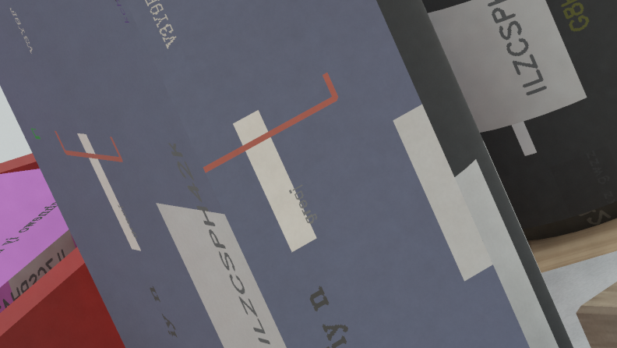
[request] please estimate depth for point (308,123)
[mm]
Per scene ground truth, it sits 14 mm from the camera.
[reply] Roughly 460 mm. The 14 mm figure must have the wrong number or unit.
